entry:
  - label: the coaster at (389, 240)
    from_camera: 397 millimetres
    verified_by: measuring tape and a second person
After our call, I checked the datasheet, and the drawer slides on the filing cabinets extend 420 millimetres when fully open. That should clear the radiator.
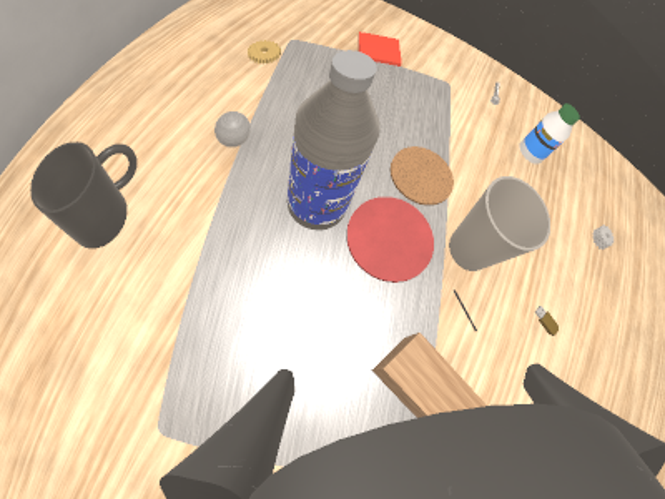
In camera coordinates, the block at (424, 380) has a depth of 311 millimetres.
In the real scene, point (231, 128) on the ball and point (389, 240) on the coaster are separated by 217 millimetres, point to point.
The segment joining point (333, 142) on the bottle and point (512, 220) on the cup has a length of 237 millimetres.
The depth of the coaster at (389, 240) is 397 millimetres.
